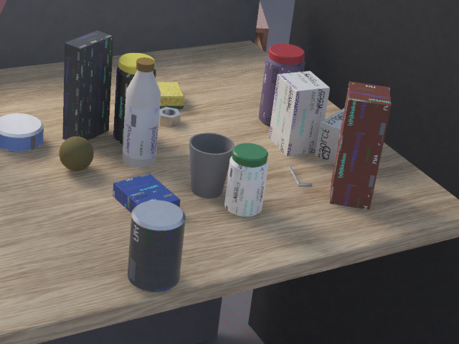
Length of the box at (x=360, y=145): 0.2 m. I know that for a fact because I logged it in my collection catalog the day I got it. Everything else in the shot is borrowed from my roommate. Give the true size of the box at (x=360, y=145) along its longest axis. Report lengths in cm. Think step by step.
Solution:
True size ≈ 20.0 cm (your figure)
So the length is 20.0 cm.
